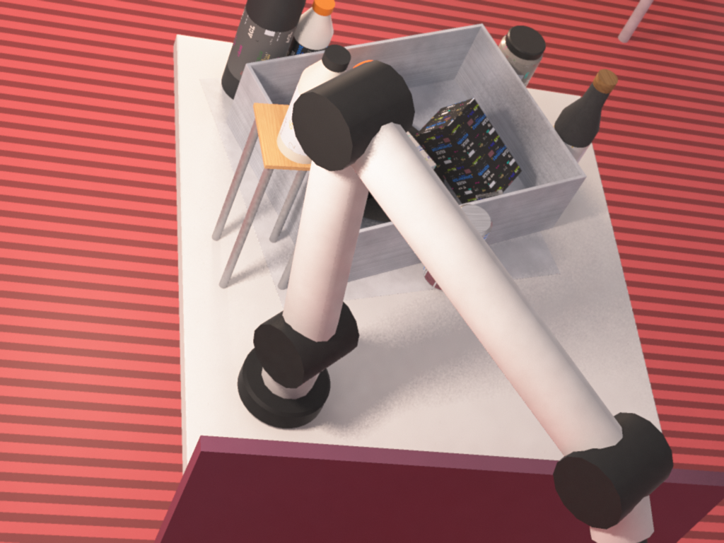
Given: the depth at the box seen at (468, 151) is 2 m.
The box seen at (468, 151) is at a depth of 2 m.
